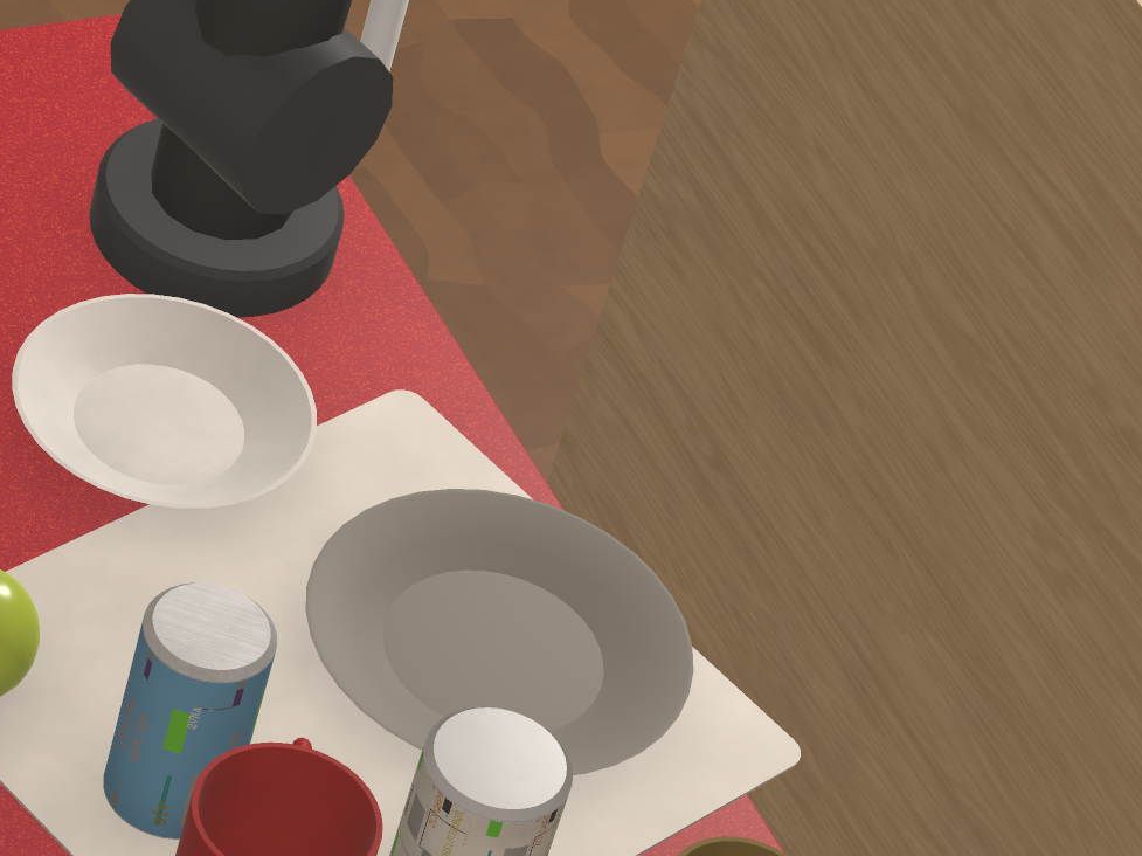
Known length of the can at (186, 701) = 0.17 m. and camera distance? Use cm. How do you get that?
Real size = 17.0 cm (given)
Edges: (157, 836), (222, 586)
Apparent size = √((222 − 157)² + (836 − 586)²) = 258 px
Focal length ≈ 5020 px
Depth = focal length × real size ÷ apparent size = 5020 × 17.0 ÷ 258 = 330.8 cm
